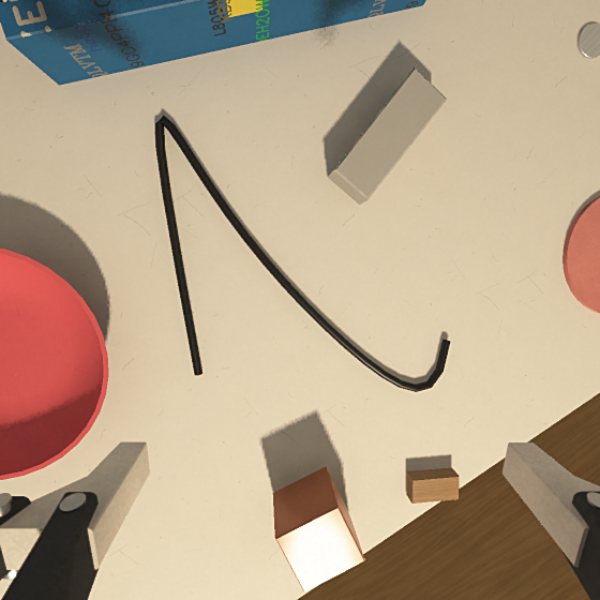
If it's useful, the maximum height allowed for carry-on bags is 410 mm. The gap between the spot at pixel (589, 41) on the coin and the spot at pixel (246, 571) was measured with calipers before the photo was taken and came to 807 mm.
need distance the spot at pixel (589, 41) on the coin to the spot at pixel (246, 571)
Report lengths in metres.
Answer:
You said it's 0.807 meters.
